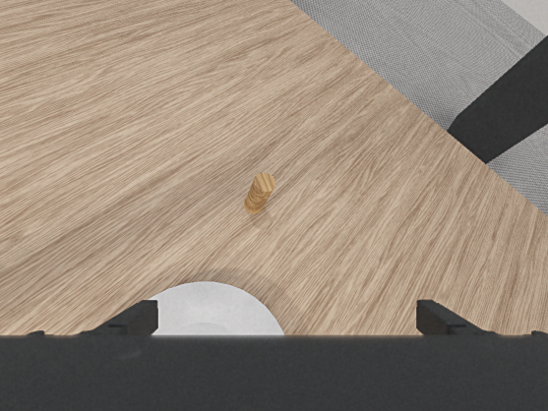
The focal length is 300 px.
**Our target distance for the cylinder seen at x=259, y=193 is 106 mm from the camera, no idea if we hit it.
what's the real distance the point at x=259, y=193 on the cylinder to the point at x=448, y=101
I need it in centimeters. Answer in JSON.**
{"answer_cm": 206.1}

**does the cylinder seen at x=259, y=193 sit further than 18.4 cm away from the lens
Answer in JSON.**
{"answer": true}

